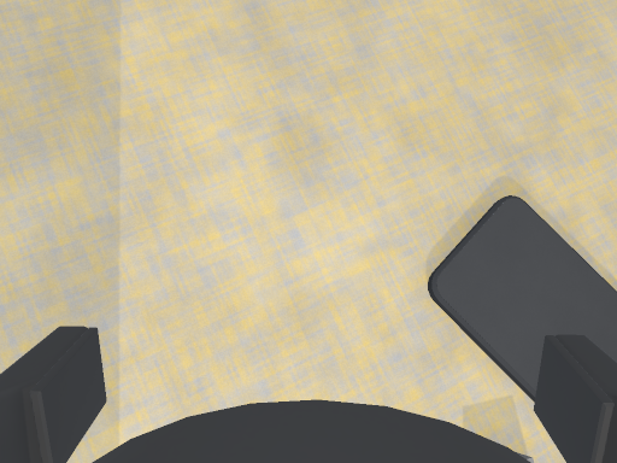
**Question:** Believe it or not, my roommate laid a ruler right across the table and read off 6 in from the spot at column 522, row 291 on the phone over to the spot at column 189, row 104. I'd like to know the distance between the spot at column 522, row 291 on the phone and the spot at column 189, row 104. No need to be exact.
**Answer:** 6 in

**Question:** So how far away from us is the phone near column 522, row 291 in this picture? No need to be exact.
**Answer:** 8 in

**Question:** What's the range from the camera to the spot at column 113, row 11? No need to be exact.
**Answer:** 8 in

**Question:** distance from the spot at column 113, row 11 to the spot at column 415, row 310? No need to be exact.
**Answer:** 7 in

